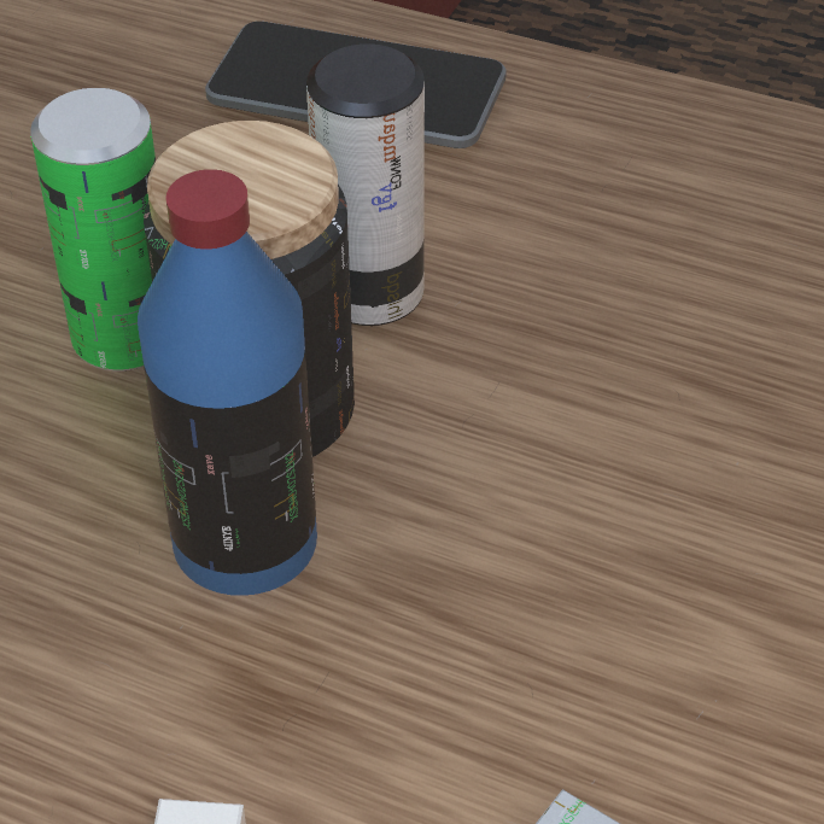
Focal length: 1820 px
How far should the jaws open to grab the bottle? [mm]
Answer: 63
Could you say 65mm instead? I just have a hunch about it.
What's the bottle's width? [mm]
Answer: 63
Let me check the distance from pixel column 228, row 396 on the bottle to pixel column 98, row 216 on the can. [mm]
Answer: 153
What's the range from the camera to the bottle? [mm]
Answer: 701
